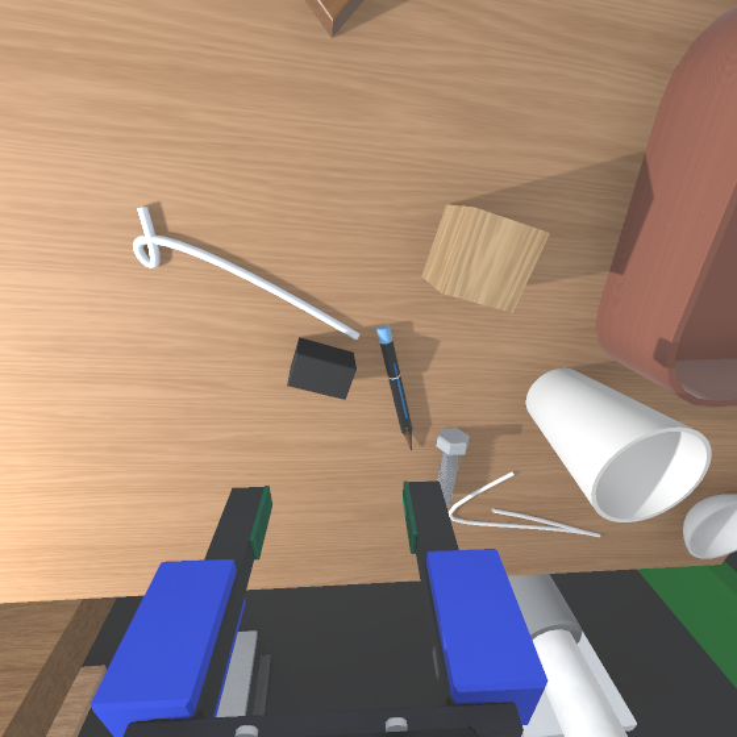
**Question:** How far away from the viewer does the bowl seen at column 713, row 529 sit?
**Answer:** Along the camera's viewing axis, the bowl seen at column 713, row 529 is 0.426 m out.

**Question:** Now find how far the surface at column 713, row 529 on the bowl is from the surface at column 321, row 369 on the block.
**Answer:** From the surface at column 321, row 369 on the block to the surface at column 713, row 529 on the bowl it is 0.51 m.

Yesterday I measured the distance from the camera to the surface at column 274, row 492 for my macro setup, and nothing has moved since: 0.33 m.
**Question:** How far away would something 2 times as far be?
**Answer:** It works out to 0.66 m.

